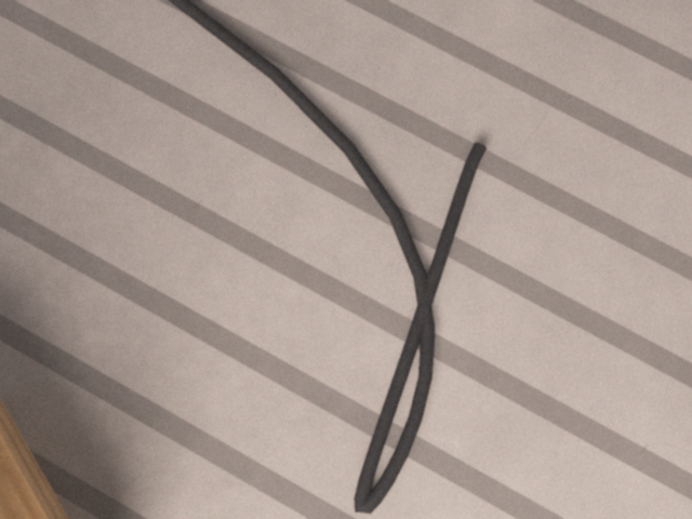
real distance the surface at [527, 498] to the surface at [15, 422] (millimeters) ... 184
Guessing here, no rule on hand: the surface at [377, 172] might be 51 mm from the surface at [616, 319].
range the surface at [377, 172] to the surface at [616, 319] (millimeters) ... 104
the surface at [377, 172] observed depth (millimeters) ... 542
